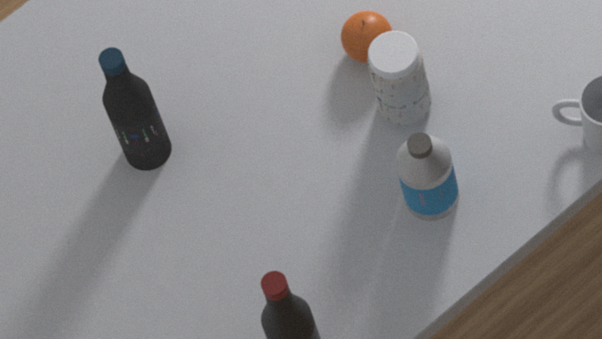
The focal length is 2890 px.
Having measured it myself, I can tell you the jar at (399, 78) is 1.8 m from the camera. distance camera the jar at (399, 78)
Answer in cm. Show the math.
Distance ≈ 180.0 cm (given)
No estimate is needed, so the answer is 180.0 cm.
